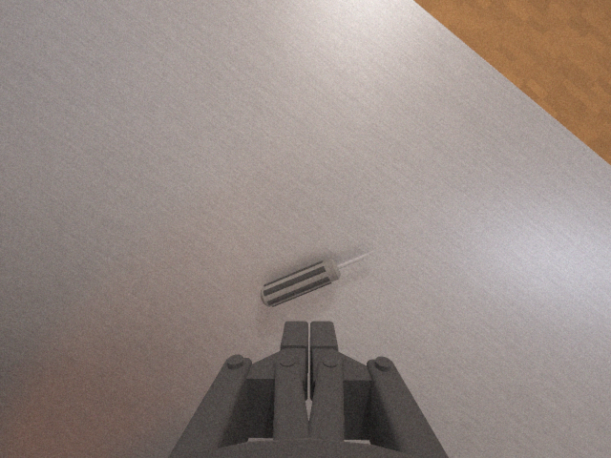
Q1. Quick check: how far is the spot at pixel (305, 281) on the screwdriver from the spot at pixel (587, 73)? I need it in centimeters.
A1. 130.1 cm

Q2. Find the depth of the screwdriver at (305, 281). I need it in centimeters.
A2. 19.4 cm

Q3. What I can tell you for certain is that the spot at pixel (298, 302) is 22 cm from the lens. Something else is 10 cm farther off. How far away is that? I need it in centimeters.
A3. 32 cm

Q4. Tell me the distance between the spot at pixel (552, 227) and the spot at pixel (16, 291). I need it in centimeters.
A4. 49 cm

